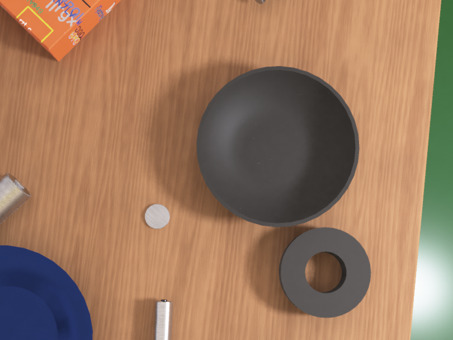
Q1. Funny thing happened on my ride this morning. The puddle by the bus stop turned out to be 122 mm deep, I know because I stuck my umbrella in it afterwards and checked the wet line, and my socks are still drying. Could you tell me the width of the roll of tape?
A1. 71 mm, roughly.

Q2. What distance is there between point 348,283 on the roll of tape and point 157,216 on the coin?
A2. That's roughly 160 mm.

